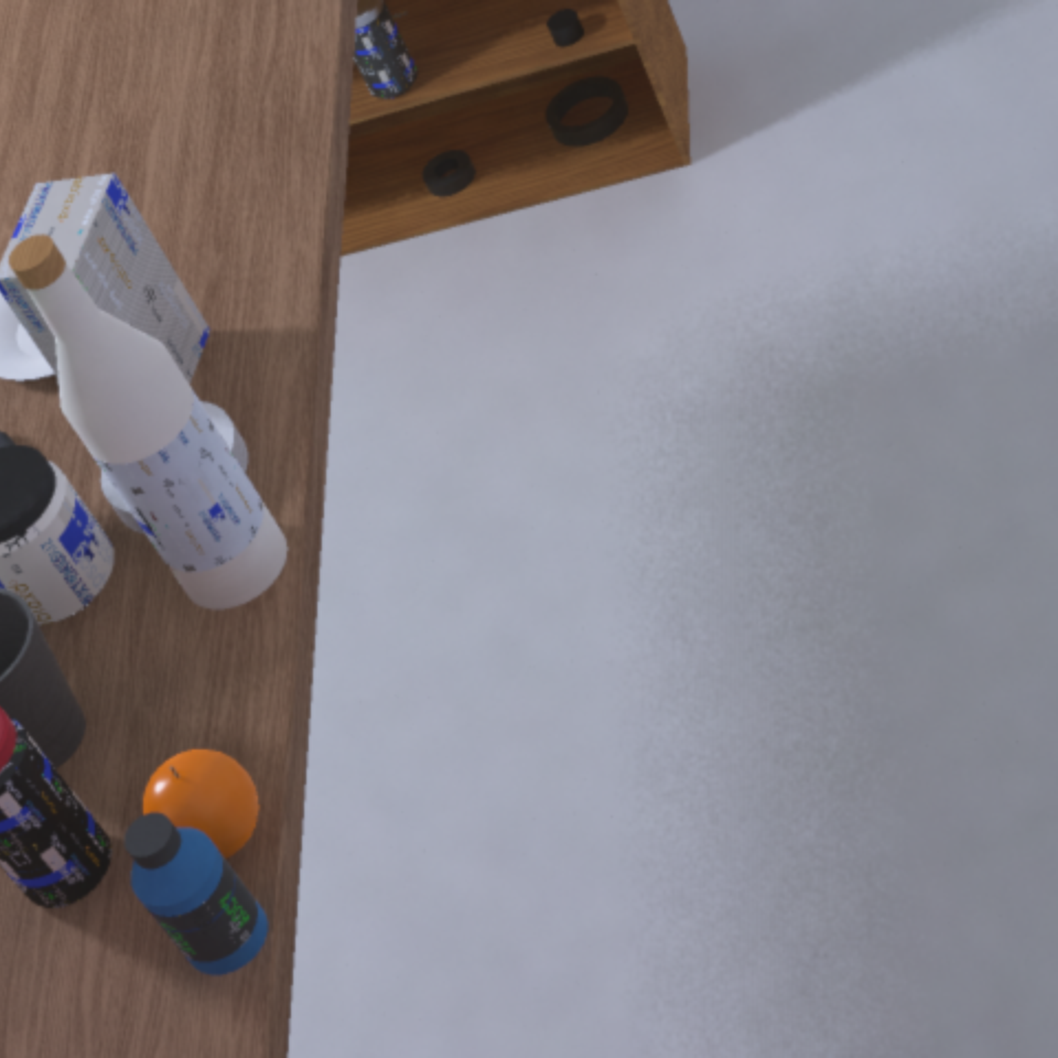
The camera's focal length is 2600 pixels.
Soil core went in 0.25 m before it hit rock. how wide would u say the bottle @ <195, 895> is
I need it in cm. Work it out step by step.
Depth ≈ 148.8 cm
Opposite edges: (157, 918), (228, 862)
Size in the image = √((228 − 157)² + (918 − 862)²) = 90 px
True size = depth × size in the image / focal length = 148.8 × 90 / 2600 = 5.2 cm
